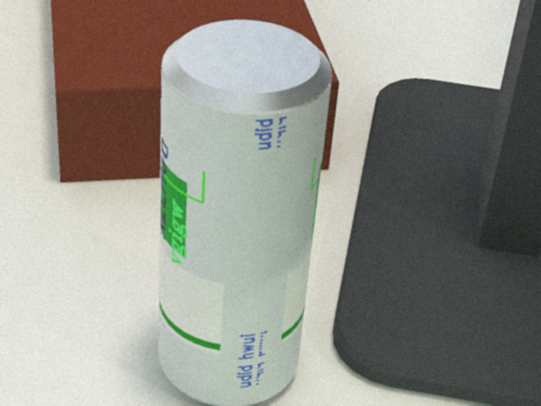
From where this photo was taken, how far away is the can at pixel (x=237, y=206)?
0.351 meters.

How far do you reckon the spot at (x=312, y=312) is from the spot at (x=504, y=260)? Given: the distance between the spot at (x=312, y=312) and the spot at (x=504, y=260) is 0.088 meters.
0.088 meters.

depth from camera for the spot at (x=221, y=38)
0.363 meters.

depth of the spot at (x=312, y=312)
0.464 meters.

